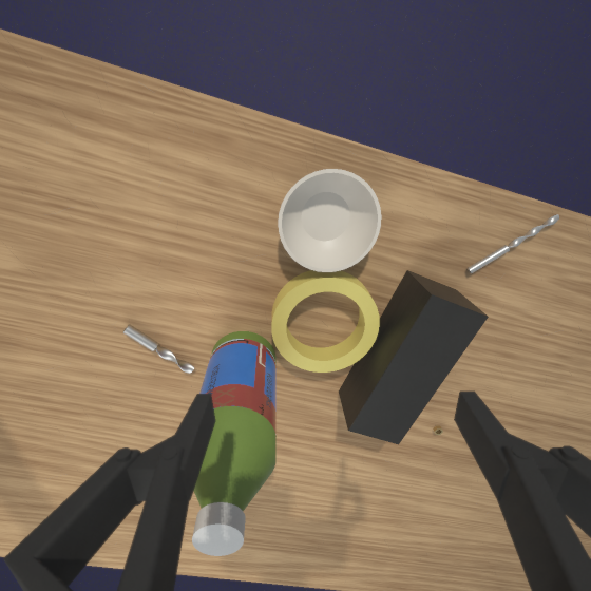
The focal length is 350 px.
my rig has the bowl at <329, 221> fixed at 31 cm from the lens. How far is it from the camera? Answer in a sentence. The camera is separated from the bowl at <329, 221> by 31 cm.
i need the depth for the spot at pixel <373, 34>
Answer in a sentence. The spot at pixel <373, 34> sits 100.6 cm from the camera.
